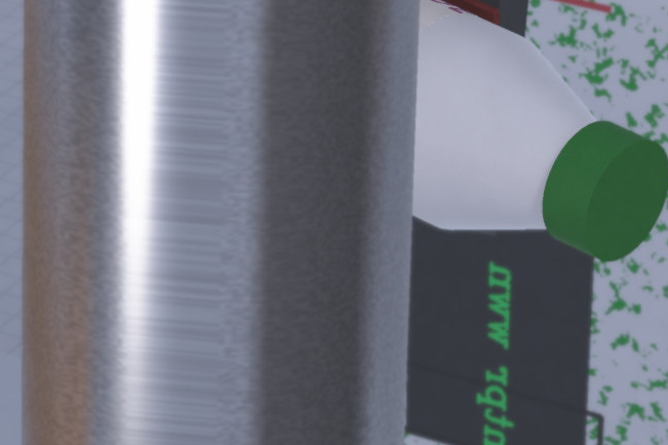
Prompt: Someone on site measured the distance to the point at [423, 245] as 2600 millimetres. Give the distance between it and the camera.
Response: 2600 millimetres

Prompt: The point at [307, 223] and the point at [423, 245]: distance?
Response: approx. 1963 millimetres

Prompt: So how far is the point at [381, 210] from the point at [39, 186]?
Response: approx. 55 millimetres

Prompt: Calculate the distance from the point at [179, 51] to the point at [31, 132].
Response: approx. 37 millimetres

